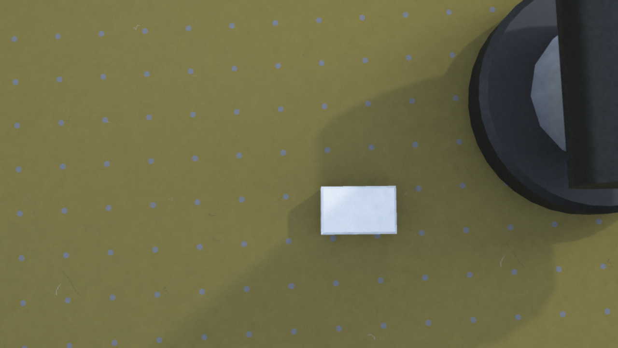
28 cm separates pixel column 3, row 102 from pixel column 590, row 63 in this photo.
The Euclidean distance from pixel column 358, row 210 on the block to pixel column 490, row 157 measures 7.1 cm.
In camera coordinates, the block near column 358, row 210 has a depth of 34.7 cm.
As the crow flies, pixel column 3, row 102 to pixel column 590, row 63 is 28 cm.
